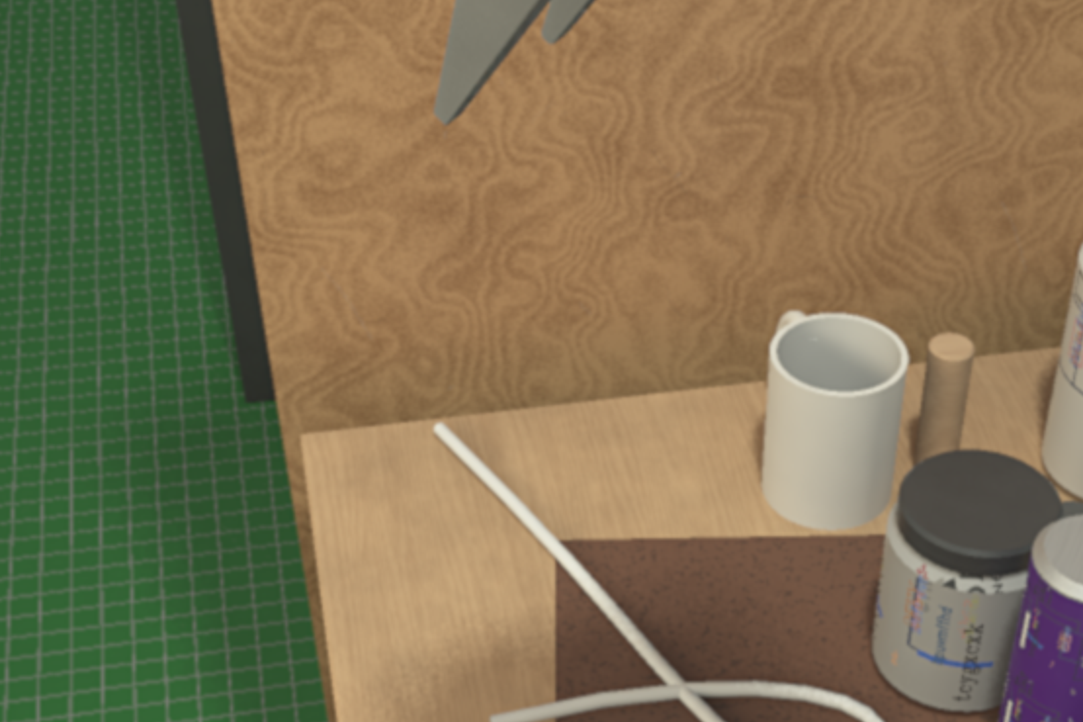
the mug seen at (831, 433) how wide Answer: 6.5 centimetres.
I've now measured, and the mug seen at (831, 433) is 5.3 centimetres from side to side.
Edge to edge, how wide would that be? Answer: 5.3 centimetres.
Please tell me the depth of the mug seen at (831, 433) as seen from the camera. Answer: 75.2 centimetres.
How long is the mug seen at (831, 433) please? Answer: 8.8 centimetres.
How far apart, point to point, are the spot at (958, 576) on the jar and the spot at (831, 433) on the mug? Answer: 11 centimetres.
